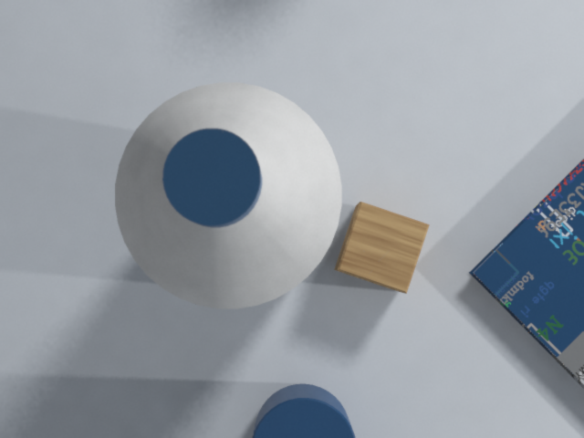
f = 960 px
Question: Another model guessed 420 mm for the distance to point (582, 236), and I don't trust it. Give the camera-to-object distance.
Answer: 589 mm.

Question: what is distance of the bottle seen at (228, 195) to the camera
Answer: 293 mm.

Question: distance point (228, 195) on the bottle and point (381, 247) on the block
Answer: 278 mm.

